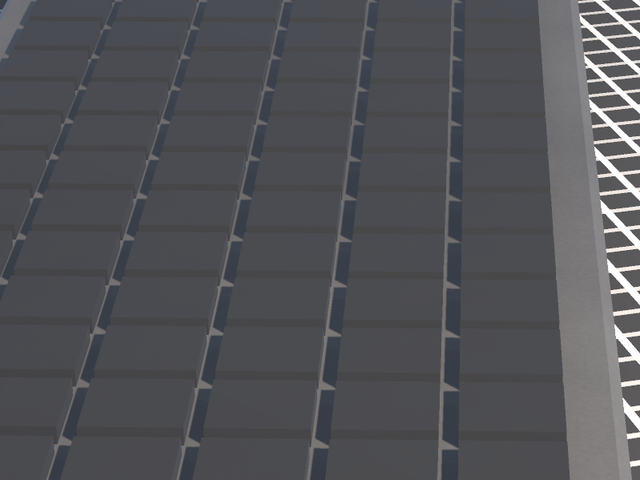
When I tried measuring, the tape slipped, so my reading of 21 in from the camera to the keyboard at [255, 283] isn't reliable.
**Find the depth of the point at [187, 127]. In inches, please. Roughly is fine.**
19 in

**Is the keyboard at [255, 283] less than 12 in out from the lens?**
no

